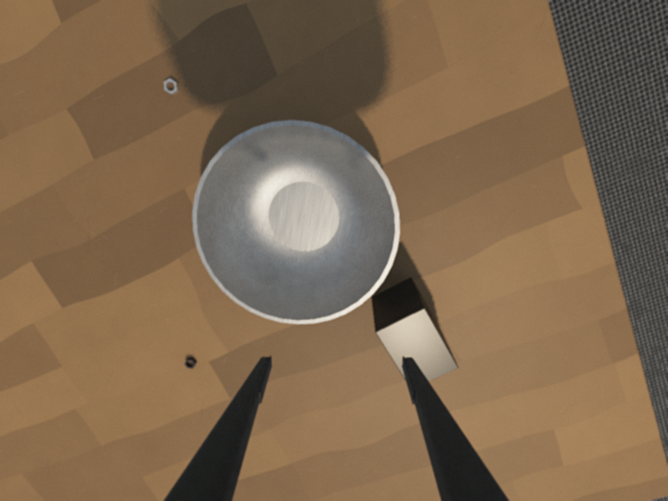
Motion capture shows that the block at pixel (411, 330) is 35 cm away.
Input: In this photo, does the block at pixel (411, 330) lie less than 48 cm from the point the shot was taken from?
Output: yes
